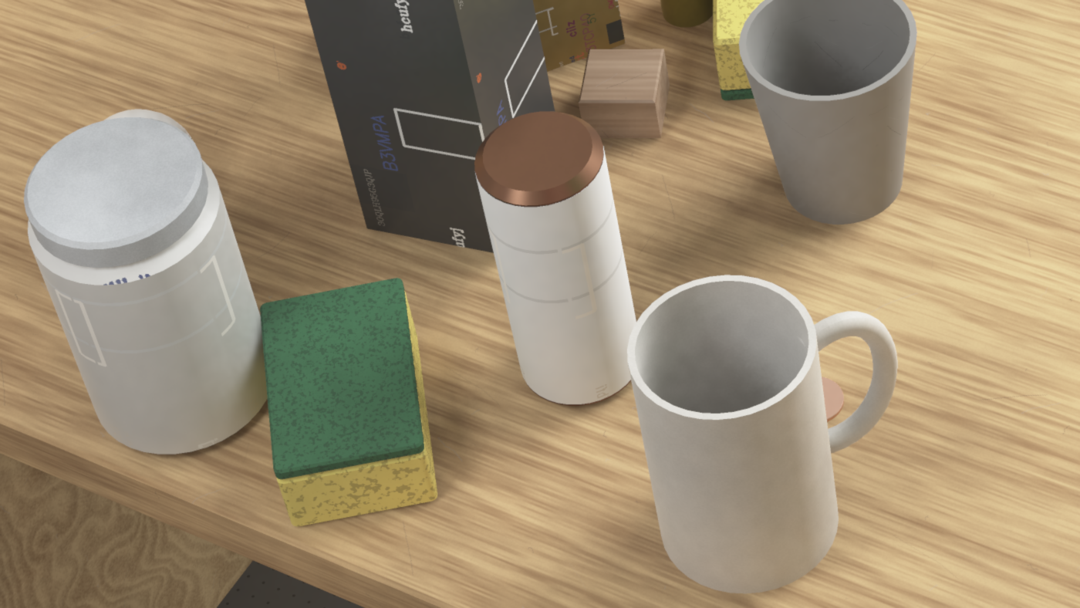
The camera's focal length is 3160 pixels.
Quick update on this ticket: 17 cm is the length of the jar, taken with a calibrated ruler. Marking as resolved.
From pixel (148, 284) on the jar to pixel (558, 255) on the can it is 19 cm.
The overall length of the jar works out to 17 cm.
